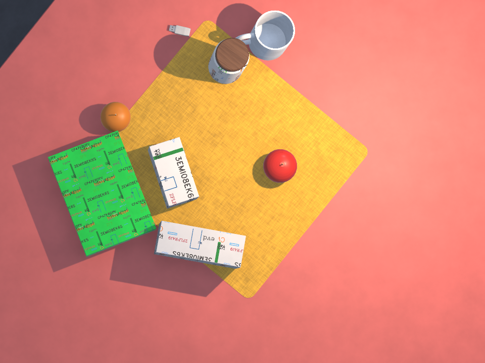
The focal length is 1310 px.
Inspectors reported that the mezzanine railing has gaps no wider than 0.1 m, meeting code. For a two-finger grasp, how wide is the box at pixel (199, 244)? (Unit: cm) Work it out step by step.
Depth ≈ 253.4 cm
Endpoints: (197, 261), (203, 228)
Size in the image = sqrt((203 - 197)^2 + (261 - 228)^2) = 34 px
Actual size = depth * size in the image / focal length = 253.4 * 34 / 1310 = 6.6 cm
